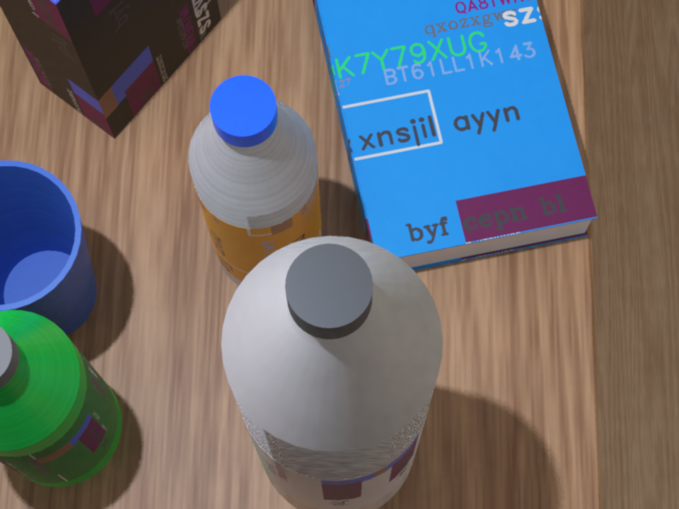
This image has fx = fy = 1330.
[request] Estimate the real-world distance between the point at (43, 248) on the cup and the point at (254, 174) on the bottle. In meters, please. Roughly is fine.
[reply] In the real scene, the point at (43, 248) on the cup and the point at (254, 174) on the bottle are separated by 0.2 meters, point to point.
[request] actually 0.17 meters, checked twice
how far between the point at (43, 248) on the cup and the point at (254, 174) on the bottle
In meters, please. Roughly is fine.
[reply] The 3D distance between the point at (43, 248) on the cup and the point at (254, 174) on the bottle comes to 0.17 meters.
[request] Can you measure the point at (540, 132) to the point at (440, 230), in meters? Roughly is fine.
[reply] Measured in 3D, the distance from the point at (540, 132) to the point at (440, 230) is 0.07 meters.
